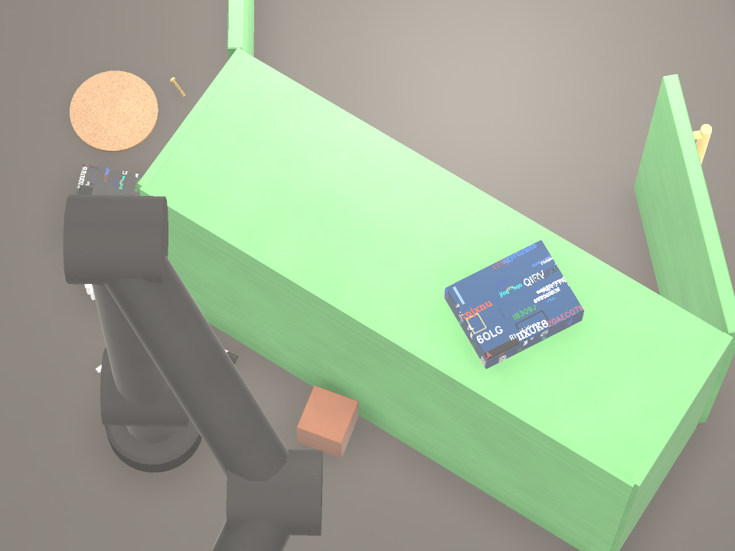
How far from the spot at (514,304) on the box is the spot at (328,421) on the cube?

They're about 1 foot apart.

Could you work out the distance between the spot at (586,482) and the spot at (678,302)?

Around 0.9 feet.

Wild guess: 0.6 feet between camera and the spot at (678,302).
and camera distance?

Approximately 8.1 feet.

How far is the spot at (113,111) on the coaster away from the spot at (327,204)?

1.3 feet or so.

